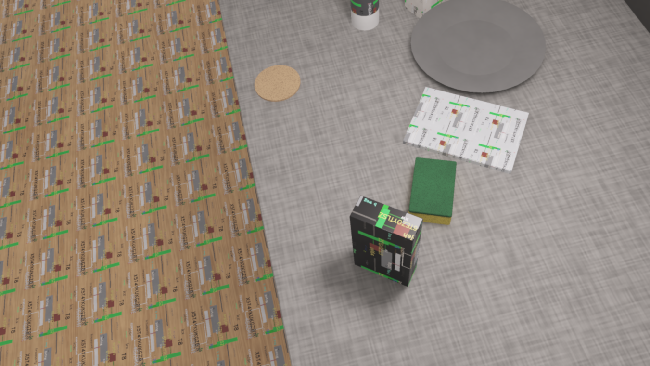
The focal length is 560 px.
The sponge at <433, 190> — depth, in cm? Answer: approximately 94.8 centimeters
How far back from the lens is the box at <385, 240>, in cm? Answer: approximately 79 centimeters
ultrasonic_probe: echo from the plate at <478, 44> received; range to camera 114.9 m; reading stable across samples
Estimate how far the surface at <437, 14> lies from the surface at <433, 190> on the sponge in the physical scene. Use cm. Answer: approximately 44.6 centimeters
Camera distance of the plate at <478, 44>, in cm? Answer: 114.9 m can't be right. It looks like about 114.9 centimeters.
